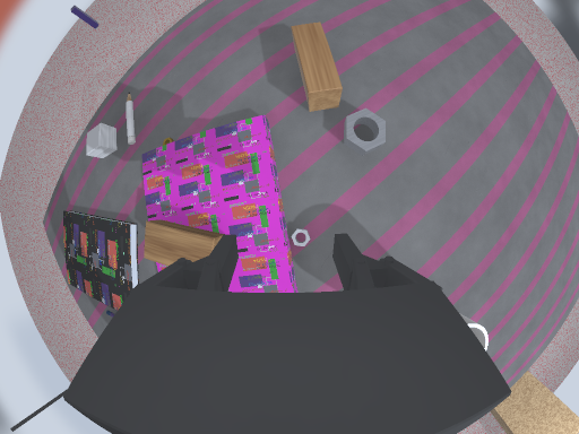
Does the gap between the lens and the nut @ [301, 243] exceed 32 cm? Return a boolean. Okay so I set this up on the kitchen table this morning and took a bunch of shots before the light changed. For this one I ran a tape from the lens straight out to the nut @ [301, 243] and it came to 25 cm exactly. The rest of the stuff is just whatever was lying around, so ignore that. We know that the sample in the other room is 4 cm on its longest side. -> false
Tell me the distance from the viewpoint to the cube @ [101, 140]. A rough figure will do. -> around 25 cm
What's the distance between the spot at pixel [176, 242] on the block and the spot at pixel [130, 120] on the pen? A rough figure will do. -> around 22 cm
